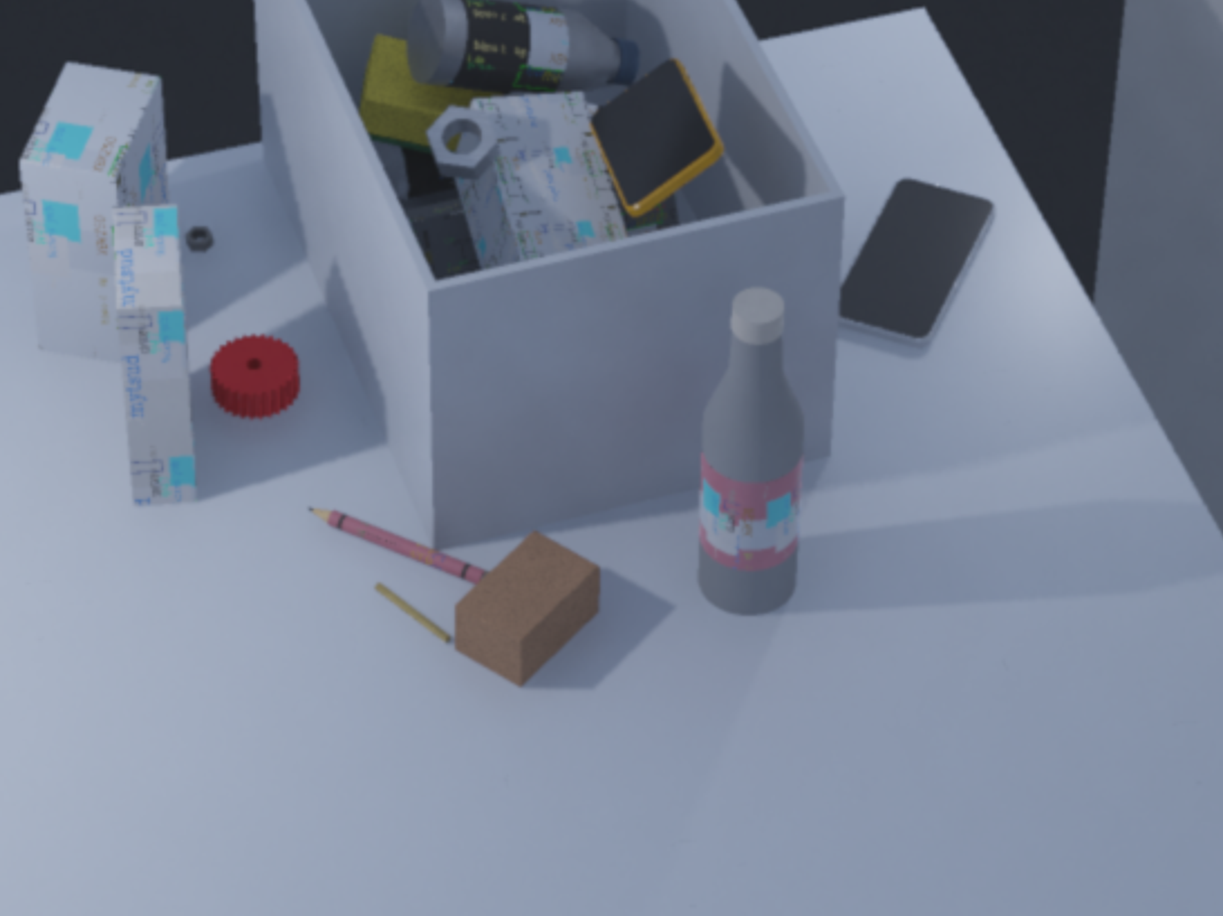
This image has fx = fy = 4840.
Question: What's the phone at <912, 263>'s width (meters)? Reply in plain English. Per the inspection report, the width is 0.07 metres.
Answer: 0.07 metres

